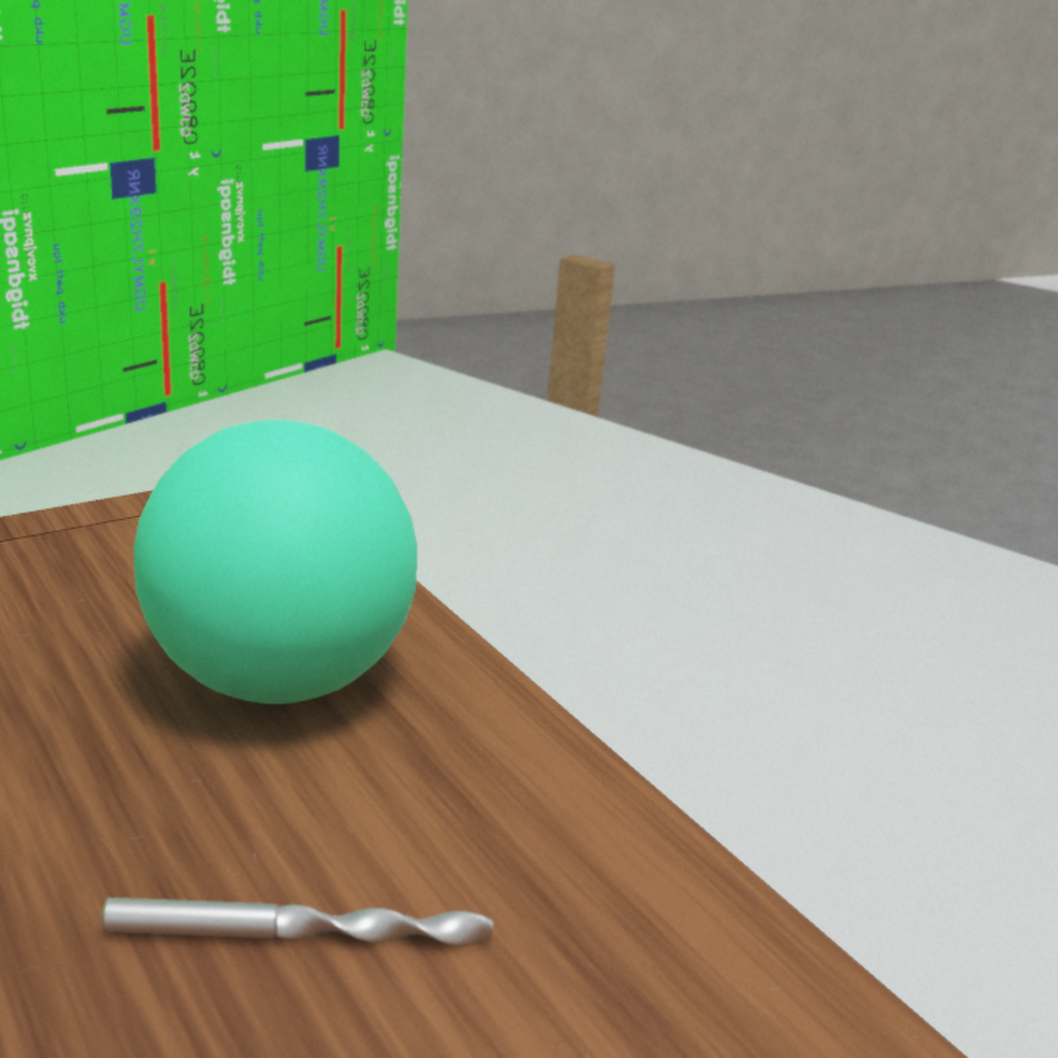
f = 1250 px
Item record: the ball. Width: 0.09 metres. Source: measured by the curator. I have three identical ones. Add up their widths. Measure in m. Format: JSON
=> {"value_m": 0.27}
